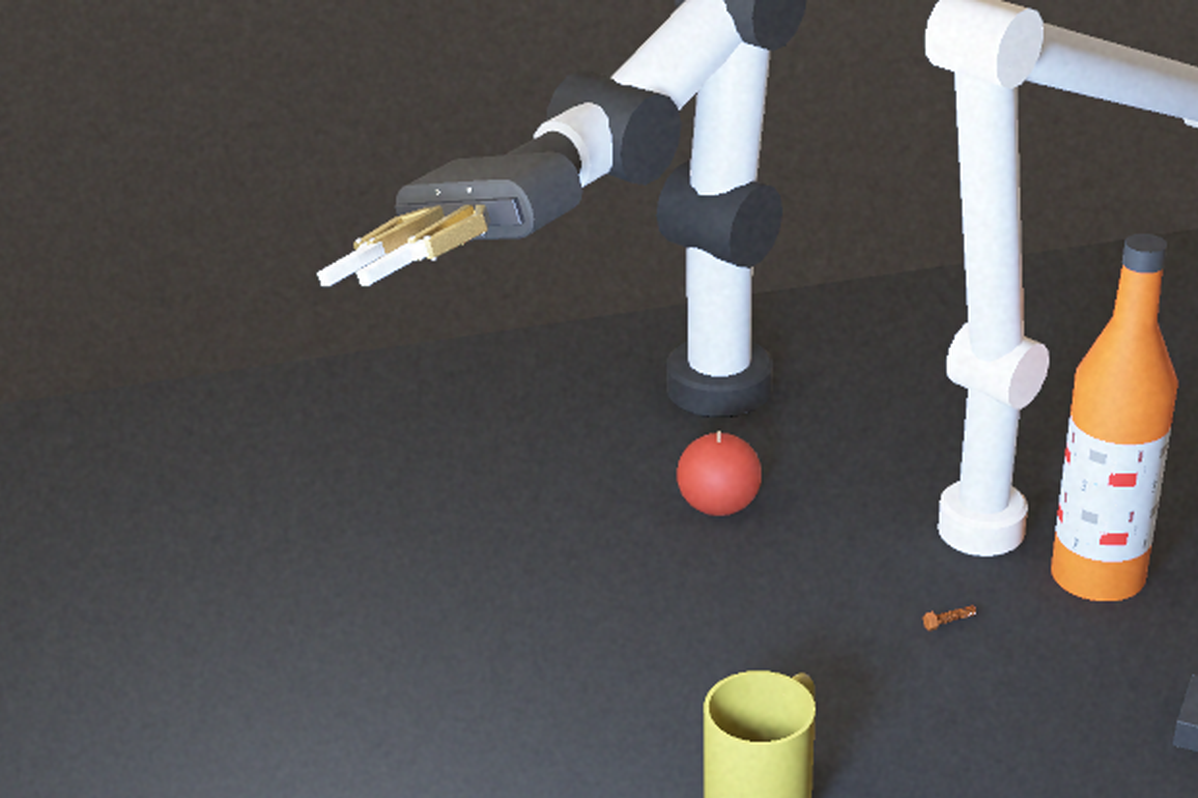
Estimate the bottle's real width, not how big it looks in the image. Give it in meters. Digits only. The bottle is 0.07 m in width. 0.07
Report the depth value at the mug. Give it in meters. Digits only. 1.16
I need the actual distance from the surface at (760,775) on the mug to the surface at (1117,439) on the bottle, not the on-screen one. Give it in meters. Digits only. 0.37
